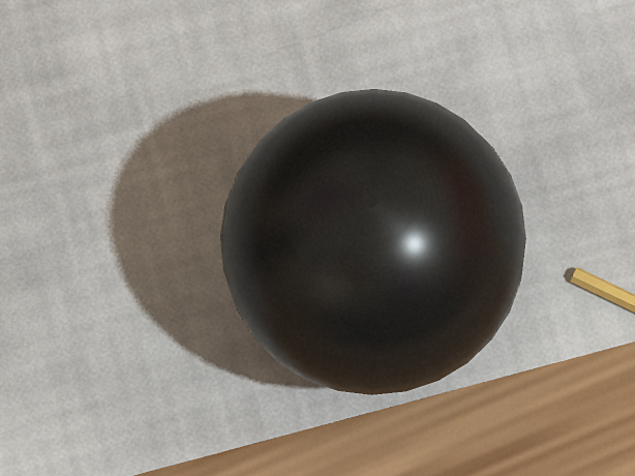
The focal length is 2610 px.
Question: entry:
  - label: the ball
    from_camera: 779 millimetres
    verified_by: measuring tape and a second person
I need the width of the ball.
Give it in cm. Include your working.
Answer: Distance ≈ 77.9 cm, as given
Opposite edges: (265, 349), (480, 134)
Size in the image = √((480 − 265)² + (349 − 134)²) = 304 px
True size = distance × size in the image ÷ focal length = 77.9 × 304 ÷ 2610 = 9.1 cm
